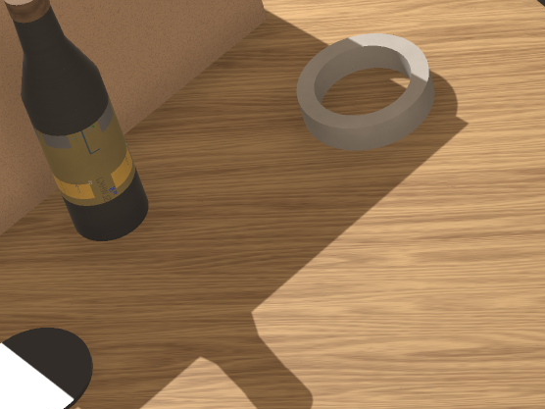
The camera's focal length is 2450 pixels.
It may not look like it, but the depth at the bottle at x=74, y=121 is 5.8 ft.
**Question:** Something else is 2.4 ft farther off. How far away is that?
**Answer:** 8.2 ft

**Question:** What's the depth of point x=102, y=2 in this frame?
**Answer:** 6.1 ft

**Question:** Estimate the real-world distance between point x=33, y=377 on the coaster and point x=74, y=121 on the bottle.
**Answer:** 0.6 ft

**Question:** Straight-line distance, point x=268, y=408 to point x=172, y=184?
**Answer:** 0.8 ft

